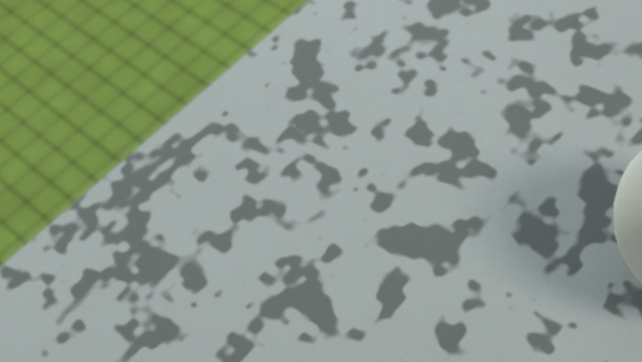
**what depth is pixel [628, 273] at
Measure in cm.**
27.8 cm

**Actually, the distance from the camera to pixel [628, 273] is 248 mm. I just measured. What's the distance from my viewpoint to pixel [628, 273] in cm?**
24.8 cm

